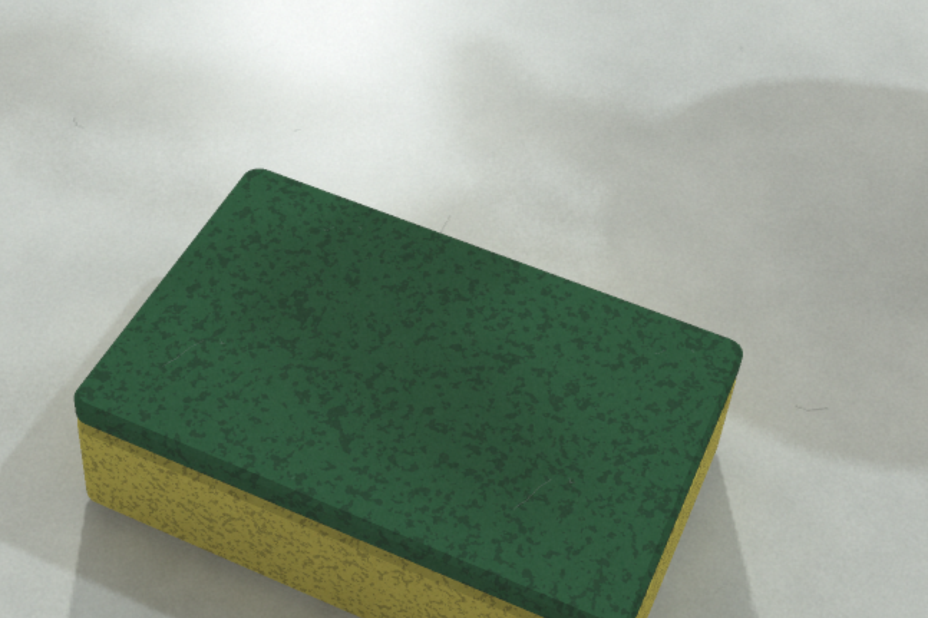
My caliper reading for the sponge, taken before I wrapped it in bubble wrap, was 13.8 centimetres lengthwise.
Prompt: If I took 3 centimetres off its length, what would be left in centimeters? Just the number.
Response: 10.8

